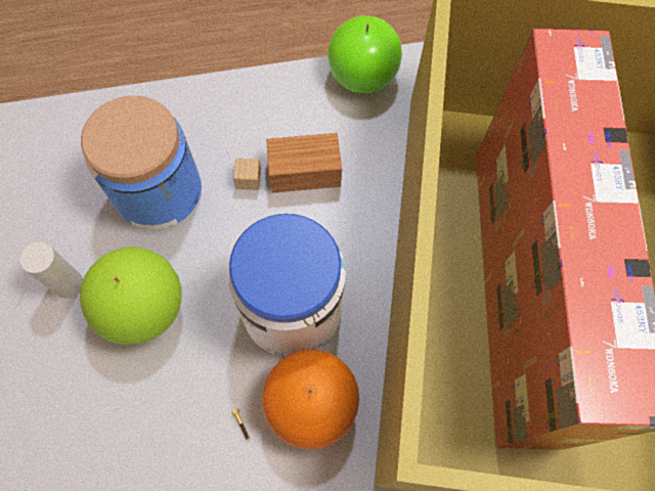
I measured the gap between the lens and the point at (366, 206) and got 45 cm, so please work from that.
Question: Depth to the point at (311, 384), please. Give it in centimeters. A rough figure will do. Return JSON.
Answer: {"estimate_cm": 35}

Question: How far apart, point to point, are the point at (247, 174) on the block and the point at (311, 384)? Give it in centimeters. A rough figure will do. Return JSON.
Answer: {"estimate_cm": 16}

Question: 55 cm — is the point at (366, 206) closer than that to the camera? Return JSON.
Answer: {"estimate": true}

